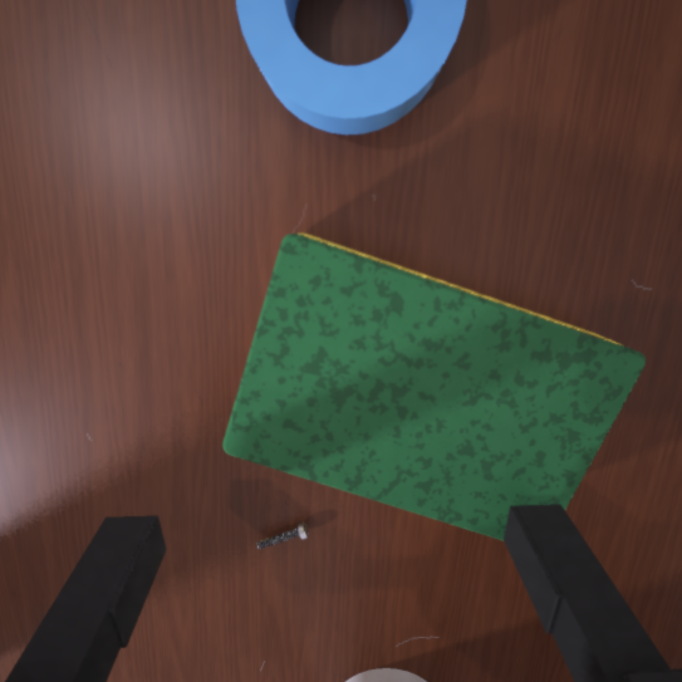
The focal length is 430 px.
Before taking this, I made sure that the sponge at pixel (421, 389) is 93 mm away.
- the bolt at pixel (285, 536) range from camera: 123 mm
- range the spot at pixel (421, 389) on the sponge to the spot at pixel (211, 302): 58 mm
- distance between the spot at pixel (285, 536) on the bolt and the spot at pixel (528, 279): 97 mm
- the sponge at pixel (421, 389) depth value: 93 mm
